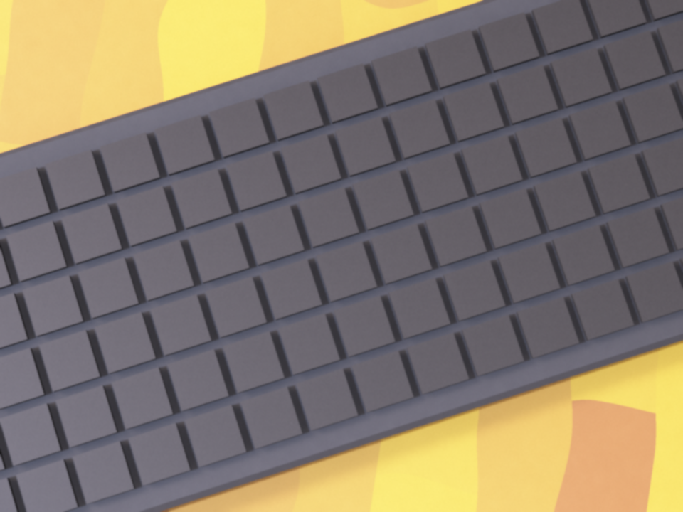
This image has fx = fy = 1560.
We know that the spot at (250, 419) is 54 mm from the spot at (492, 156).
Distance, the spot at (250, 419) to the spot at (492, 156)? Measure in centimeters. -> 5.4 cm
